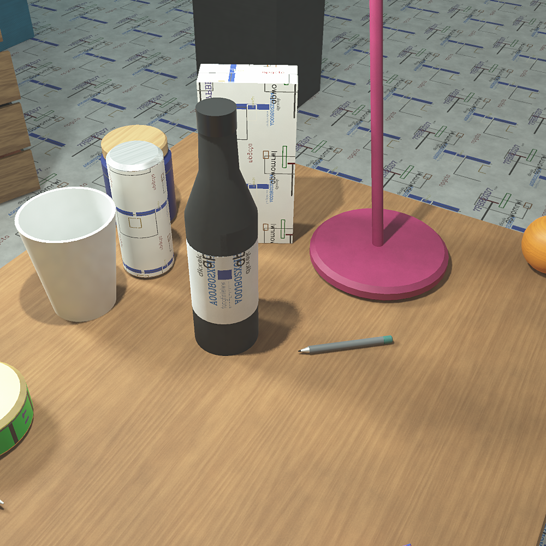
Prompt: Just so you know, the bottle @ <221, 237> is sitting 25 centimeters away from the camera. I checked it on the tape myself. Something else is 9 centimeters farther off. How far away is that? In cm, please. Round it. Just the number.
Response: 34

